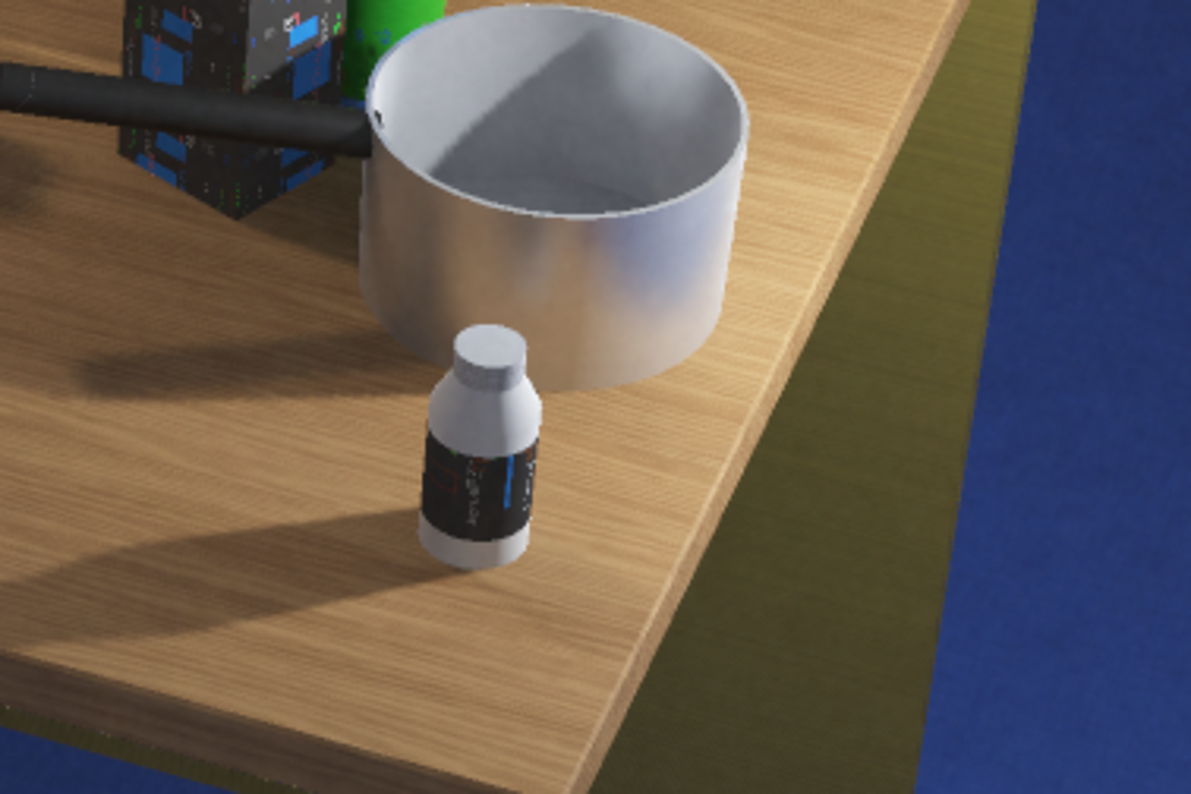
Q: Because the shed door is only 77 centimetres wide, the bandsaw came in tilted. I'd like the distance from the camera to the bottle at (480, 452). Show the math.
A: Real span ≈ 4.5 cm
Edge pixels: (425, 442), (532, 451)
Span in pixels = √((532 - 425)² + (451 - 442)²) = 107 px
Focal length ≈ 5650 px
Depth = focal length × real span / span in pixels = 5650 × 4.5 / 107 = 237.6 cm
